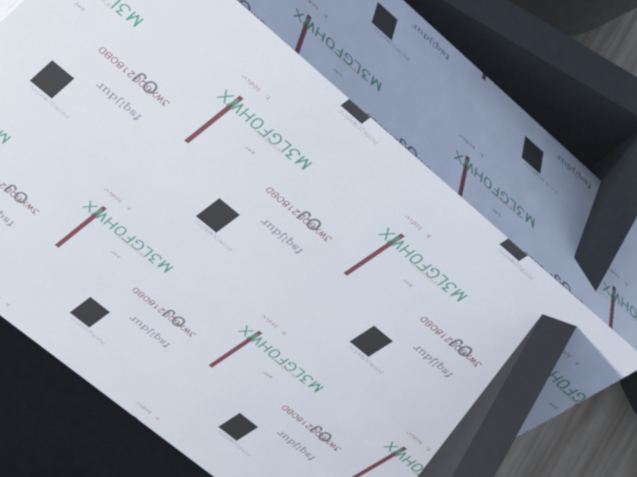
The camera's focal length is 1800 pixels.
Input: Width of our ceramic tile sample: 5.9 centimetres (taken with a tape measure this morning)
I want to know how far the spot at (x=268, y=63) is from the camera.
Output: Estimated at 51.1 centimetres.
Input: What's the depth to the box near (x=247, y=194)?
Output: Roughly 54.4 centimetres.
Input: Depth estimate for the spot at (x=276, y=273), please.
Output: 56.3 centimetres from the camera.
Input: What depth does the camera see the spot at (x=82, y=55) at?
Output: About 52.1 centimetres.
